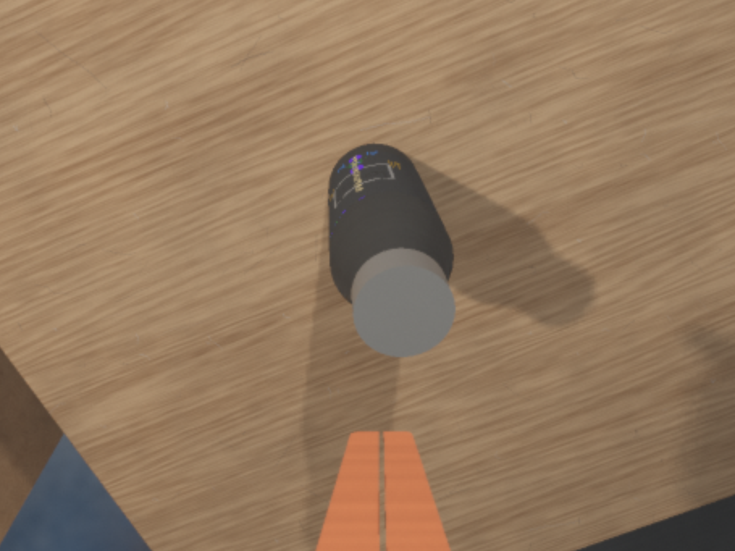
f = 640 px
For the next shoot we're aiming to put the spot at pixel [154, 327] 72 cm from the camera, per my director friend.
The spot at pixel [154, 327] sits 32 cm from the camera.
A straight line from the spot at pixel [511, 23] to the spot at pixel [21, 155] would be 22 cm long.
